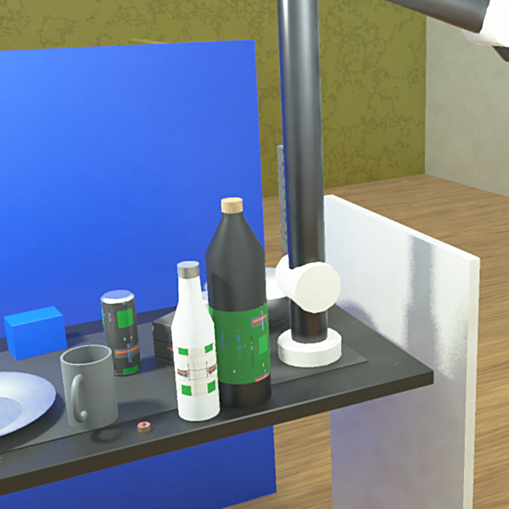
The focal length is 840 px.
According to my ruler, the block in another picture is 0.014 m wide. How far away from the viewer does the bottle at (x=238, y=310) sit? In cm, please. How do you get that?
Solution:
Real size ≈ 8.5 cm
Endpoints: (208, 304), (266, 300)
Apparent size = √((266 - 208)² + (304 - 300)²) = 58 px
Depth = focal length × real size / apparent size = 840 × 8.5 / 58 = 123.1 cm
